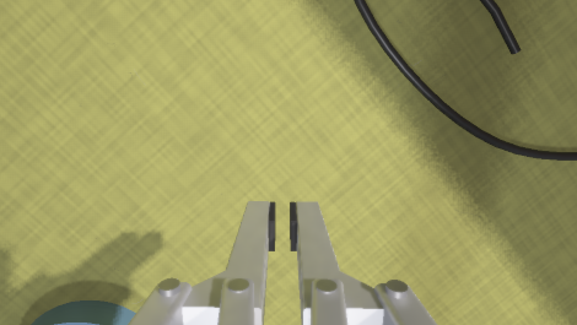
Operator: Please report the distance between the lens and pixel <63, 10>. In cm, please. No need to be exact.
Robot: 23 centimetres
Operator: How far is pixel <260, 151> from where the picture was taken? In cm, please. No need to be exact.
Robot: 26 centimetres
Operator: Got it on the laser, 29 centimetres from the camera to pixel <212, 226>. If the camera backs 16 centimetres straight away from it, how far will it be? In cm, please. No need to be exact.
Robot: 45 centimetres
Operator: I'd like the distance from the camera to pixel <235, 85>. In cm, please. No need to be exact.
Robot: 27 centimetres
